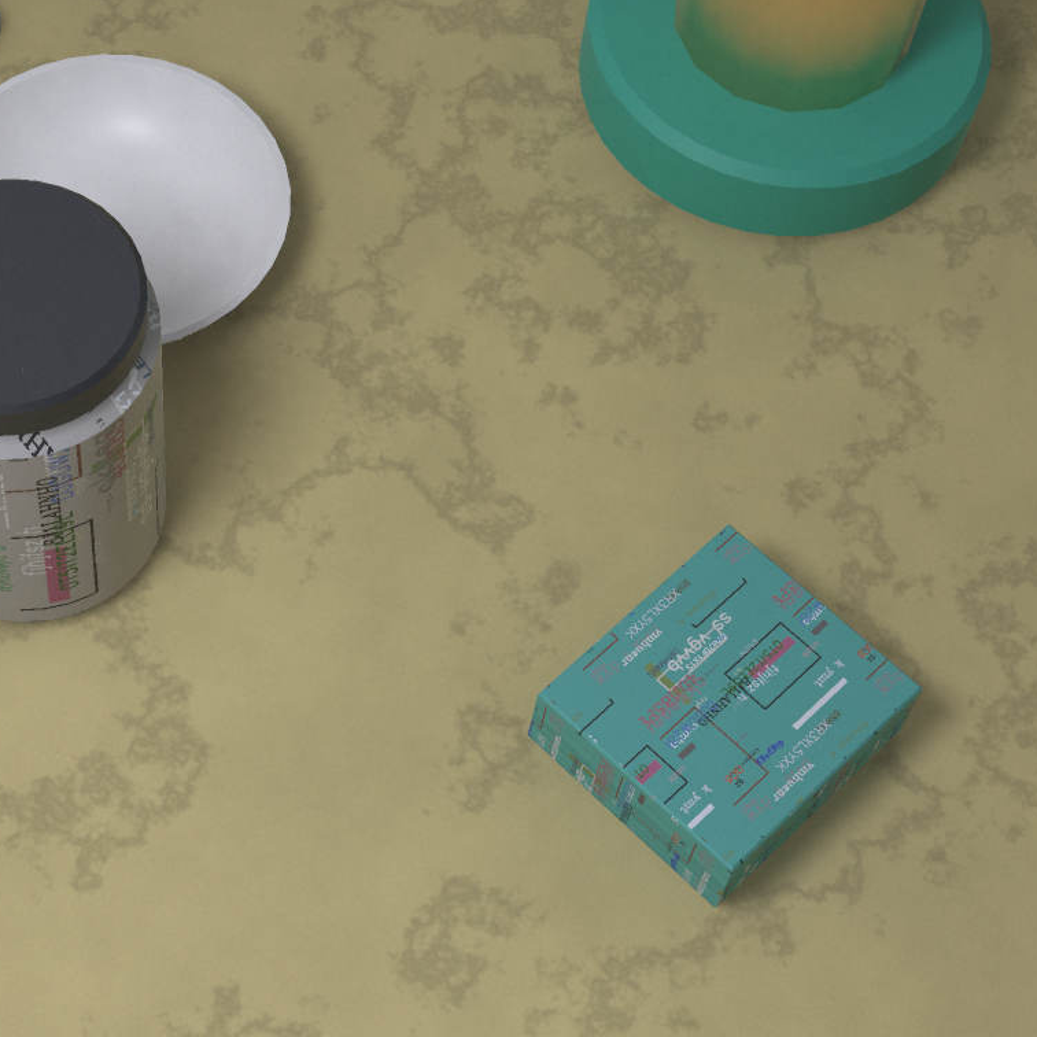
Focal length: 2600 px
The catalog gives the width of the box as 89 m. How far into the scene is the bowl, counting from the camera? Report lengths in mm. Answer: 891 millimeters
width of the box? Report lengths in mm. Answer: That 89 m doesn't fit this picture. I'd estimate 89 millimeters.
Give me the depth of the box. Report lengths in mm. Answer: 759 millimeters
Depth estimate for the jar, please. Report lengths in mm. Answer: 703 millimeters
